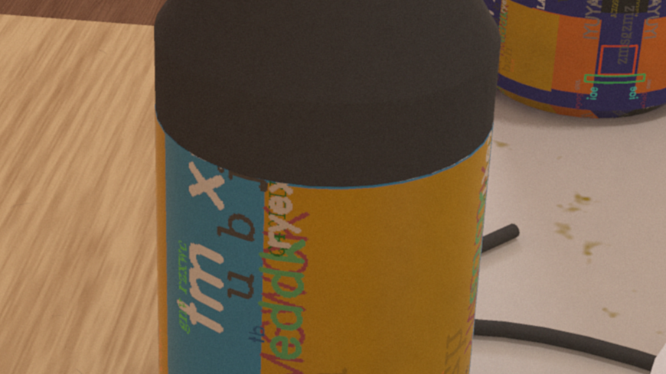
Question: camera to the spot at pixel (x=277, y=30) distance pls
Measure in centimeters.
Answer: 29cm

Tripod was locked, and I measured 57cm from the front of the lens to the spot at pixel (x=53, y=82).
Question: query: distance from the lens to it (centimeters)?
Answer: 57cm

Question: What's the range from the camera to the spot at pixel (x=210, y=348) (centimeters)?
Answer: 32.4cm

